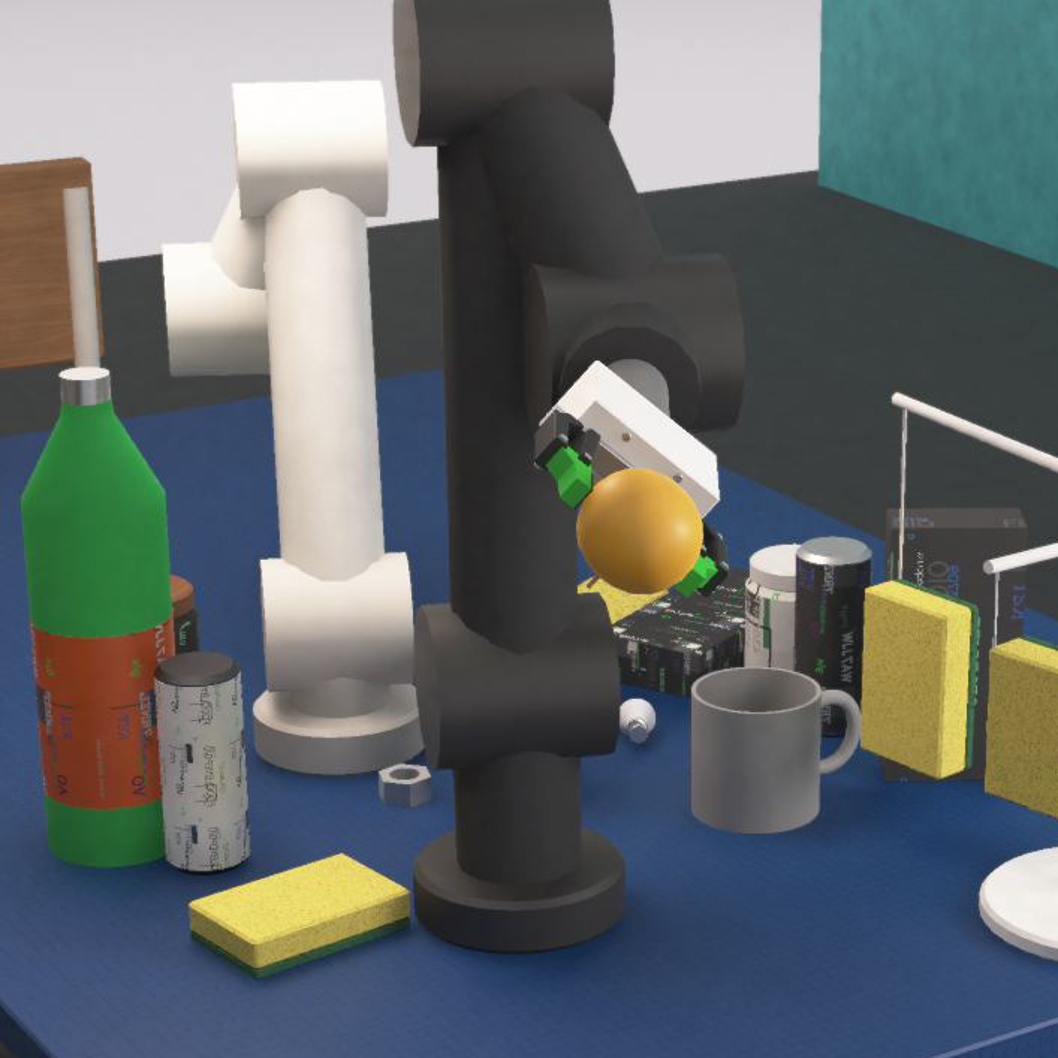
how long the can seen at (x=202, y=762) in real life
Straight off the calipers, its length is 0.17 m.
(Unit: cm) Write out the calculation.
True span = 17.0 cm (as stated)
So the length is 17.0 cm.
